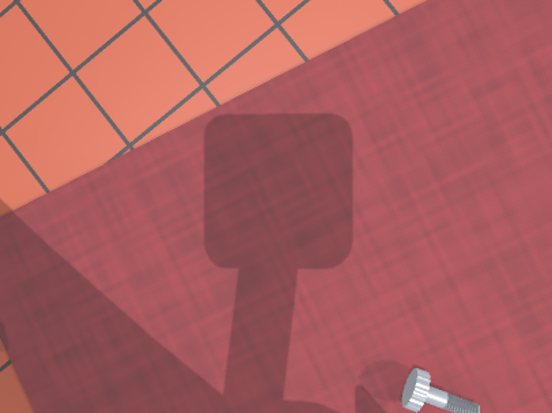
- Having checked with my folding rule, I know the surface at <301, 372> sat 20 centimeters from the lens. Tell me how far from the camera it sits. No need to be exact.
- The depth at the surface at <301, 372> is 20 centimeters.
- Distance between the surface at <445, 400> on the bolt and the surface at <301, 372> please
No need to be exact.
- A straight line from the surface at <445, 400> on the bolt to the surface at <301, 372> would be 5 centimeters long.
